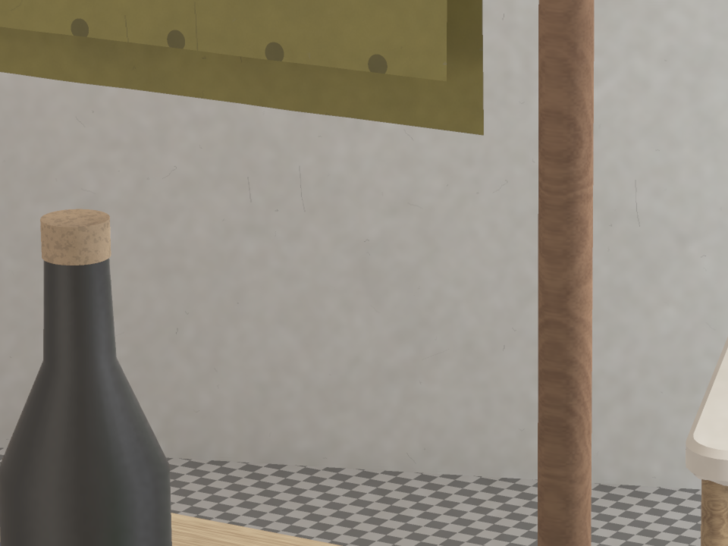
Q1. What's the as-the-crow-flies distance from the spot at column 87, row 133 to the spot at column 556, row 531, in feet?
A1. 8.5

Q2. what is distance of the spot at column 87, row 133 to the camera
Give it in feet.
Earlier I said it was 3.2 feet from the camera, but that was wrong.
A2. 14

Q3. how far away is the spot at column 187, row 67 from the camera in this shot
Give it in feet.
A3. 5.9

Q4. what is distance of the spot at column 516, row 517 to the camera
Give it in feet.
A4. 13.6

